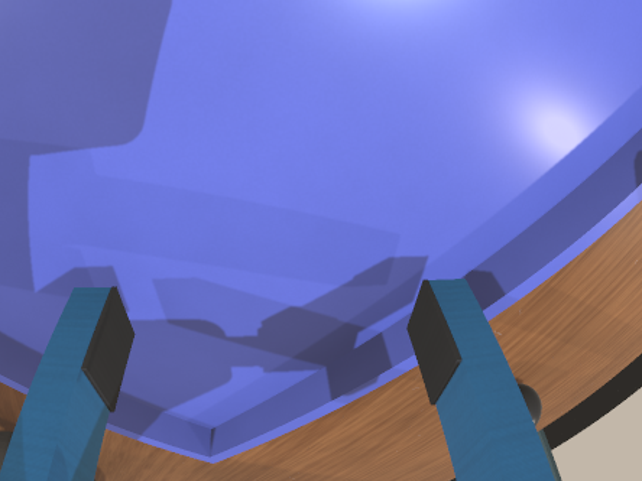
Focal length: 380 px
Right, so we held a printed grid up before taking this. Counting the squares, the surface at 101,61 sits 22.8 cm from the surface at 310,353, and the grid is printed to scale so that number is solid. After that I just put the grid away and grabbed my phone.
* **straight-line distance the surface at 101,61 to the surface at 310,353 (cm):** 22.8
